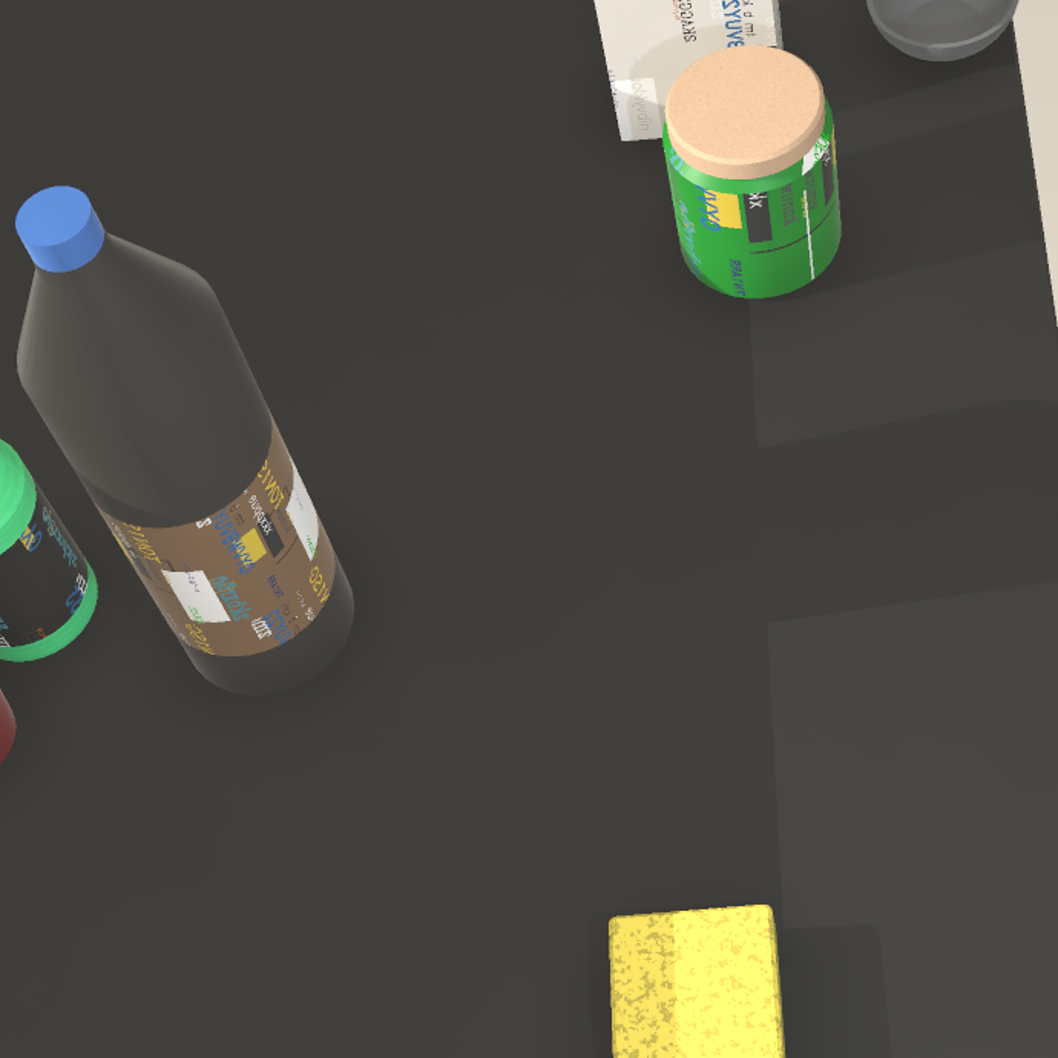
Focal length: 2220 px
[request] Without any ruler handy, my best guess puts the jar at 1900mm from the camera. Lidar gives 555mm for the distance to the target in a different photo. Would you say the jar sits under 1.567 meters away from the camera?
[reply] yes
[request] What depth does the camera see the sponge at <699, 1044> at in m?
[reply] approximately 0.941 meters
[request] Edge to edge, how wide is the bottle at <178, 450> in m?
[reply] approximately 0.086 meters
